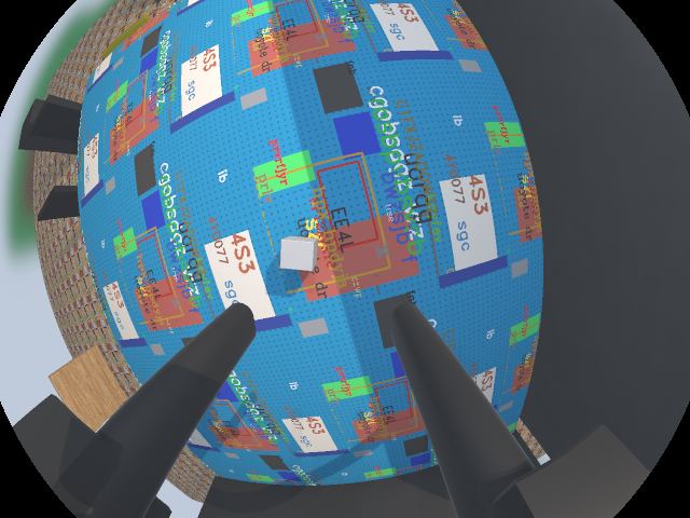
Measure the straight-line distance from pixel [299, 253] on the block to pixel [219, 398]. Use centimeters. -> 41.5
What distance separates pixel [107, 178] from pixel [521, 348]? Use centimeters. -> 103.1
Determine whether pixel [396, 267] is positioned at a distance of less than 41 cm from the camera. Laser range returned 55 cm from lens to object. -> no
